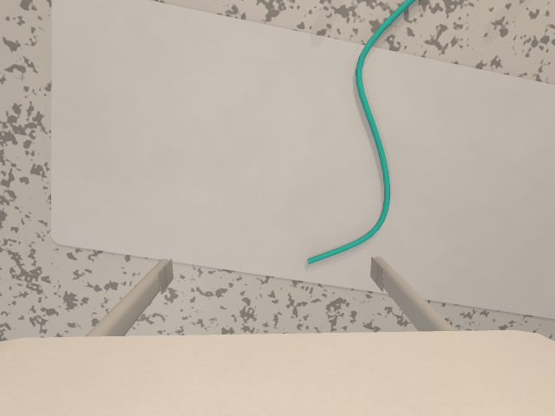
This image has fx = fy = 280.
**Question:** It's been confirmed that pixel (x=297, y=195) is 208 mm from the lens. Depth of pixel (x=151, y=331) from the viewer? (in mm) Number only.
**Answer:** 231

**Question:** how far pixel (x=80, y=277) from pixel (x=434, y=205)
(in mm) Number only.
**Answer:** 279

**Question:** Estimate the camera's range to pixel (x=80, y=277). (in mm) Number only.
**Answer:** 219

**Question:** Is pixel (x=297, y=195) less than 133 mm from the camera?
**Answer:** No

